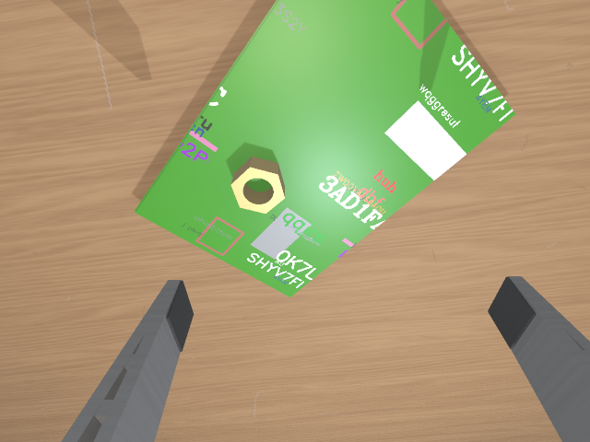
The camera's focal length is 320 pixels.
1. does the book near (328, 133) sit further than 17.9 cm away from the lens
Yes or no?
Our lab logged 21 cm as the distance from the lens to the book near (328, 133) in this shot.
Yes
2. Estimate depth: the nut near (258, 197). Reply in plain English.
The camera is 22.8 cm from the nut near (258, 197).
